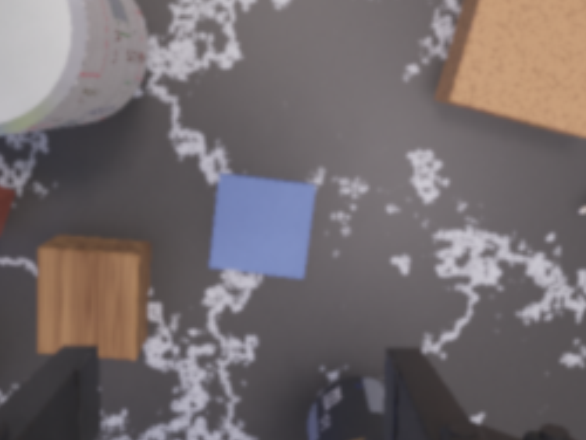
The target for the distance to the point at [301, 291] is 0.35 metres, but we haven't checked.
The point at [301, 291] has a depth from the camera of 0.358 metres.
